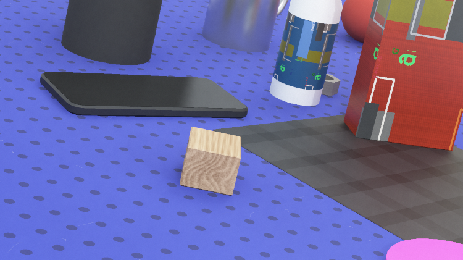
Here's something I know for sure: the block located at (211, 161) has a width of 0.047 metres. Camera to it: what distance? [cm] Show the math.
Real span ≈ 4.7 cm (from the question)
Opposite edges: (184, 155), (238, 167)
Span in the image = √((238 − 184)² + (167 − 155)²) = 55 px
Focal length ≈ 1090 px
Depth = focal length × real span / span in the image = 1090 × 4.7 / 55 = 93.1 cm
